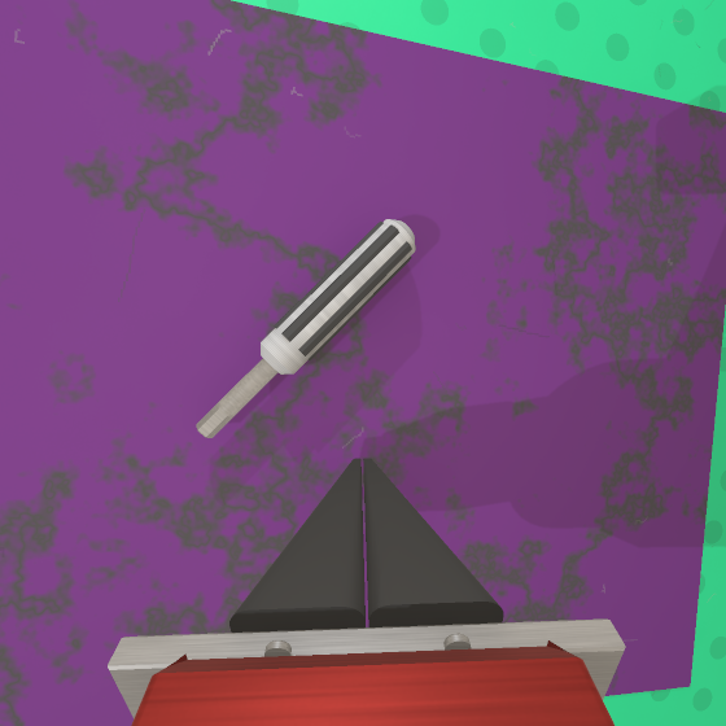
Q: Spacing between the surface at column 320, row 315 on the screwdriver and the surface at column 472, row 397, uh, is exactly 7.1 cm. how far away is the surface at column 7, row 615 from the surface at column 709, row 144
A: It comes to 33 cm.
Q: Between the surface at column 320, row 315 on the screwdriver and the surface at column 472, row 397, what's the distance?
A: It's 7.1 cm.
